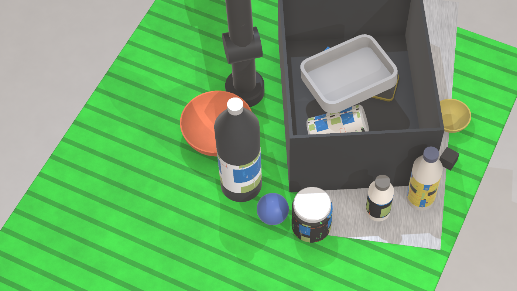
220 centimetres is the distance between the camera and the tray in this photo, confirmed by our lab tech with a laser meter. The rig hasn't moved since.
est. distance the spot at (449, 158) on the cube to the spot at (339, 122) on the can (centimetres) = 25
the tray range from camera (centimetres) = 220
